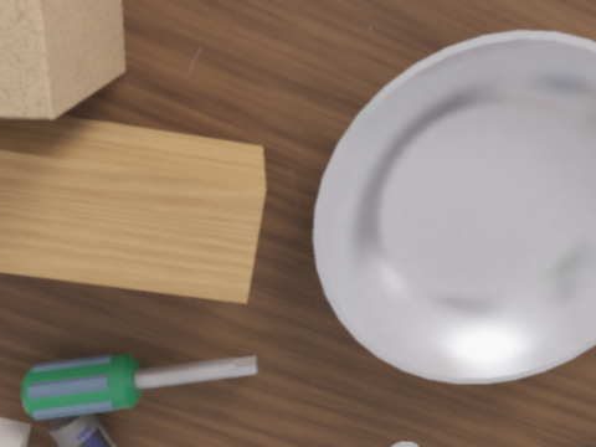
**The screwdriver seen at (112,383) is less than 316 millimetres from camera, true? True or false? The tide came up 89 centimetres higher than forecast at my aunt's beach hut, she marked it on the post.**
True.

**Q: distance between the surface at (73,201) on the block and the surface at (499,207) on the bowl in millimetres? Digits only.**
182

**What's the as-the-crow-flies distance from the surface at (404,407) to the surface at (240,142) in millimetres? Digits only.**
165

